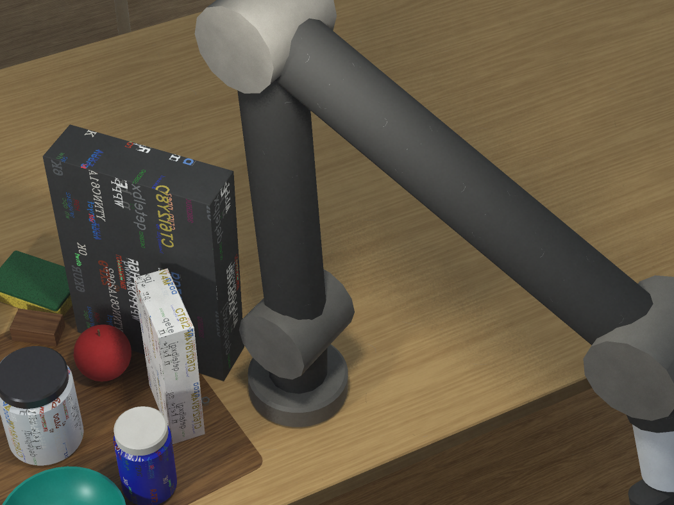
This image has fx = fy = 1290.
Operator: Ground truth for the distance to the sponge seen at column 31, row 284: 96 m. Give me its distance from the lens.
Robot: I think there's been a mix-up: it looks like 1.61 m, not 96 m.
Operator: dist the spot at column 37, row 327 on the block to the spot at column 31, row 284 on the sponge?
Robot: 0.07 m
